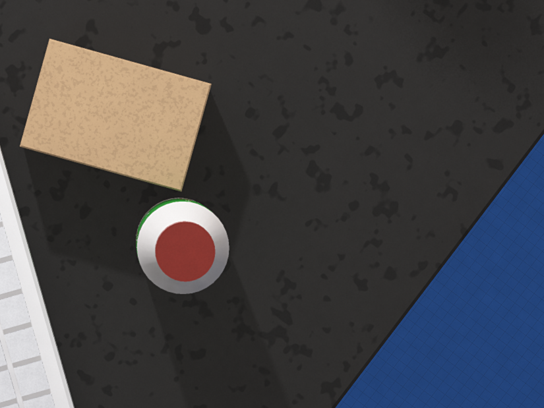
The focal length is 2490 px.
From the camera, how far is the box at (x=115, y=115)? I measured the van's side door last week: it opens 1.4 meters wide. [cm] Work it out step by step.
Actual size ≈ 5.9 cm
Edge pixels: (100, 169), (130, 61)
Size in pixels = √((130 − 100)² + (169 − 61)²) = 112 px
Distance from the camera = focal length × actual size / size in pixels = 2490 × 5.9 / 112 = 131.2 cm
